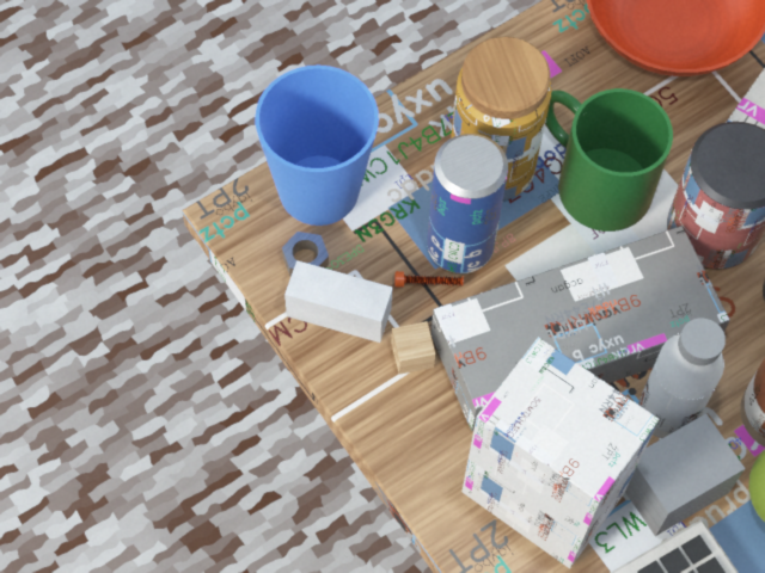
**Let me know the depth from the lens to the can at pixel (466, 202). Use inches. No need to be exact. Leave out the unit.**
48

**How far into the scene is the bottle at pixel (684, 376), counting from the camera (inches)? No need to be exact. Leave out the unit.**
46

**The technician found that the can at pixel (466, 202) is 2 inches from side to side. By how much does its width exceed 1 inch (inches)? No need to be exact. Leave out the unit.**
1

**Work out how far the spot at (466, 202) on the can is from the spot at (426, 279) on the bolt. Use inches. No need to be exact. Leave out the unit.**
5

